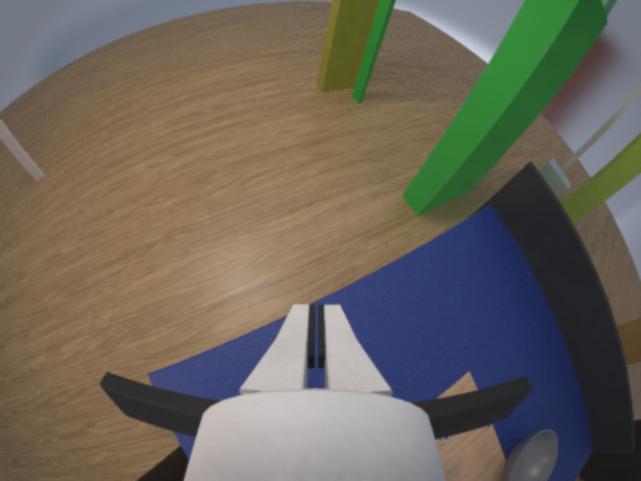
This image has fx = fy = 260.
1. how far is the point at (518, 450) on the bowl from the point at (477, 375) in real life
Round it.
0.17m.
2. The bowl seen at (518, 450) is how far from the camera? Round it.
0.23m.
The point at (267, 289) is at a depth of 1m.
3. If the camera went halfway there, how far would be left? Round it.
0.5m.
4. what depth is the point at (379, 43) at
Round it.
1.17m.
